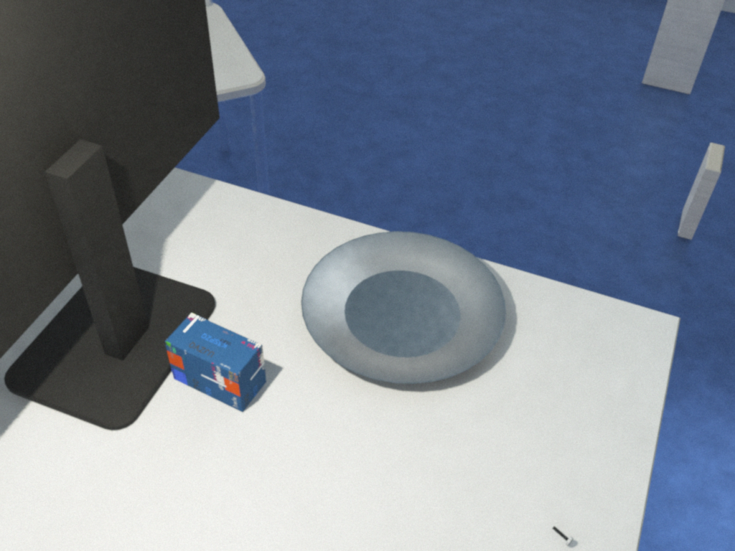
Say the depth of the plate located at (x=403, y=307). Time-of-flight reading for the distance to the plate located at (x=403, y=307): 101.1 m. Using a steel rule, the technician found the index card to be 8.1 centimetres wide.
Roughly 101.1 centimetres. The 101.1 m figure must have the wrong number or unit.

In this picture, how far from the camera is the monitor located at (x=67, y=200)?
Roughly 76.1 centimetres from the viewpoint.

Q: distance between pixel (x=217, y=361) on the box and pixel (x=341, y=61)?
approx 207.3 centimetres

